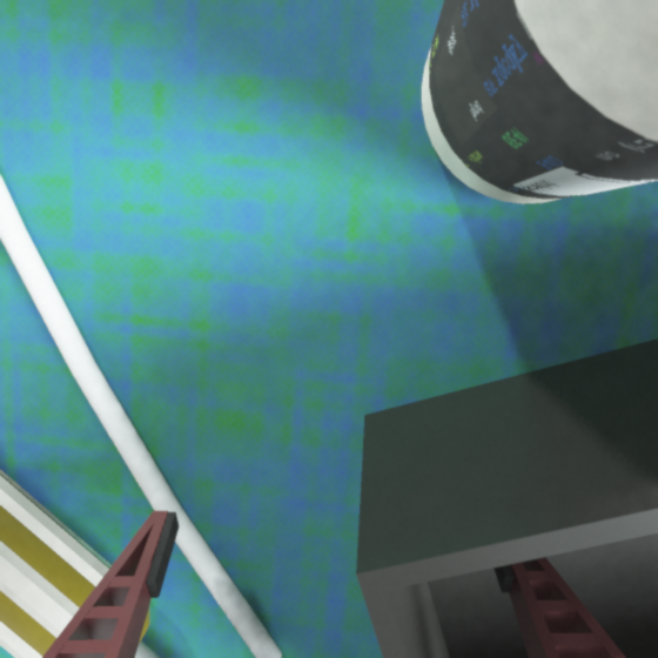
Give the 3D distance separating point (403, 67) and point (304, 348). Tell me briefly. Roughly 2.6 in in a straight line.
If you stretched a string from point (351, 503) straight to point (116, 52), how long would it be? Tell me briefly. 4.7 in
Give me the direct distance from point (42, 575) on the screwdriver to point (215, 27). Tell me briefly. The distance is about 5 in.
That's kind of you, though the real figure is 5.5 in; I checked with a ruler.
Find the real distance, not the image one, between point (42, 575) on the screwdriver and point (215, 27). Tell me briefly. I get 5.5 in.
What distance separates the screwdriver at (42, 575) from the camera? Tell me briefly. 5 in from the camera.
